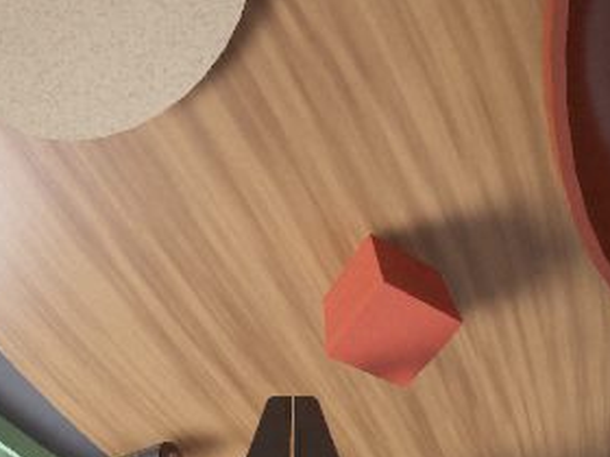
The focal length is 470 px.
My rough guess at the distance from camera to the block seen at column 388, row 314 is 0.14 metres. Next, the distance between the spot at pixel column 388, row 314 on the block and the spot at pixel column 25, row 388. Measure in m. 0.141 metres.
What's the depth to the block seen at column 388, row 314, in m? 0.107 metres.
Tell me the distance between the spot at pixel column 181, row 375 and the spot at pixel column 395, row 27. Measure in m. 0.122 metres.
